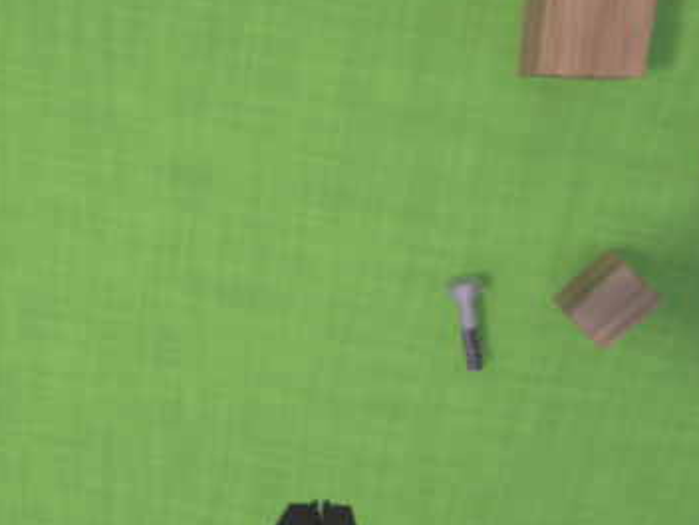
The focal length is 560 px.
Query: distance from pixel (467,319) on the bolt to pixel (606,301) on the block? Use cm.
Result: Around 5.7 cm, point to point.
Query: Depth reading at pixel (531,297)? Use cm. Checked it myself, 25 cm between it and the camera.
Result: Based on your figure, 25 cm.
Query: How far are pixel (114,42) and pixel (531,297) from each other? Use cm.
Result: It comes to 21 cm.
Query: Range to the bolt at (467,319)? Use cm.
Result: The camera is 24.4 cm from the bolt at (467,319).
